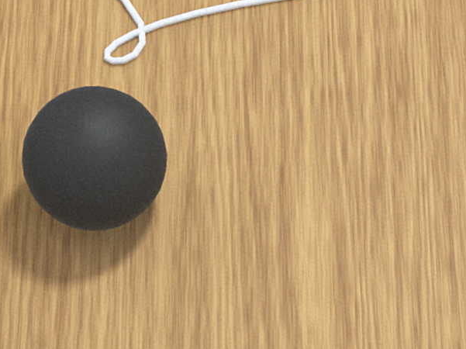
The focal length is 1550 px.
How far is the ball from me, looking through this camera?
The depth is 26.9 inches.

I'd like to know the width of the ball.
My estimate is 2.6 inches.

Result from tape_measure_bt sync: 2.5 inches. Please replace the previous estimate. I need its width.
2.5 inches

